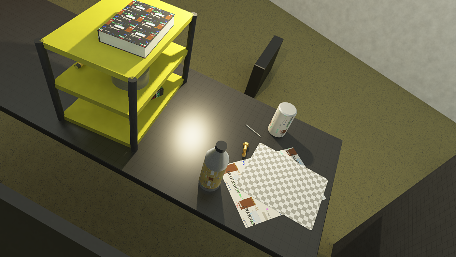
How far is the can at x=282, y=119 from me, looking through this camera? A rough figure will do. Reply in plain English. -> Roughly 102 cm.
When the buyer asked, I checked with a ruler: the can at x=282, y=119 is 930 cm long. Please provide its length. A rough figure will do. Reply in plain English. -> It looks closer to 13 cm, so I'd double-check that 930 cm.
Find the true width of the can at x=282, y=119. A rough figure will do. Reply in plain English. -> Something like 6 cm.
